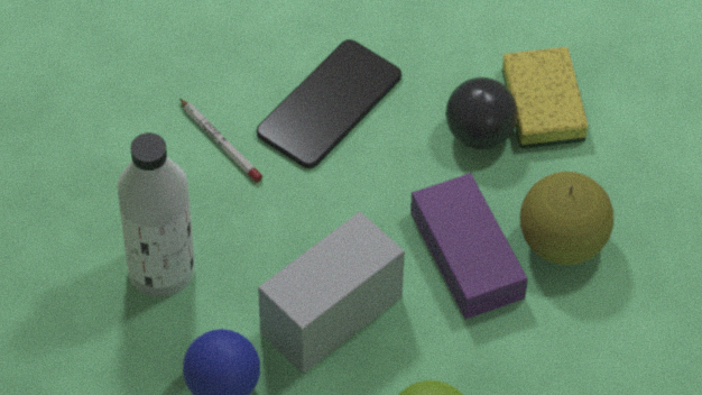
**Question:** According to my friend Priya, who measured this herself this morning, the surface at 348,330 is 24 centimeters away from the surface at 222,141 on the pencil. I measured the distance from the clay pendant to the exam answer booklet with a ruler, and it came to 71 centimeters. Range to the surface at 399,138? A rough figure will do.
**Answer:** ~216 centimeters.

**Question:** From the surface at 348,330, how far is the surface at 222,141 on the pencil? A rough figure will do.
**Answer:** 24 centimeters.

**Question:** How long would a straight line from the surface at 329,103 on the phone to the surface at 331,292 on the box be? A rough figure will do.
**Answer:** ~26 centimeters.

